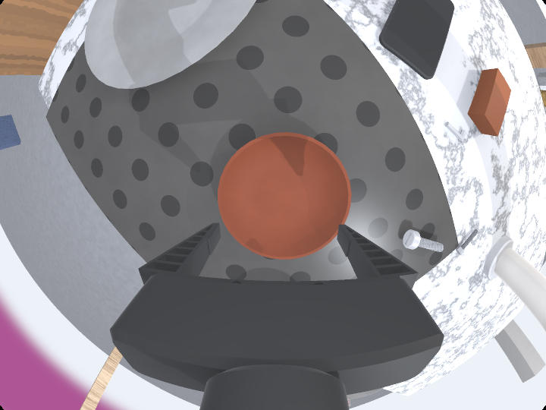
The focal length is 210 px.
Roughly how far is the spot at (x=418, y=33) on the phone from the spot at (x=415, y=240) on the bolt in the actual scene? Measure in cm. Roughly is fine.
23
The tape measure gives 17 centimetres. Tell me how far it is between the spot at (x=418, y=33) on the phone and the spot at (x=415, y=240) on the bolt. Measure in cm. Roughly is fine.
17
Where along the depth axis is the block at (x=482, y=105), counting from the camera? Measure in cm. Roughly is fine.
10
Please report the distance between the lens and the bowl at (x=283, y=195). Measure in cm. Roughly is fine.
15
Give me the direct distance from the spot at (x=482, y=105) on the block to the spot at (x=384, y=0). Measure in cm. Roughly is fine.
12
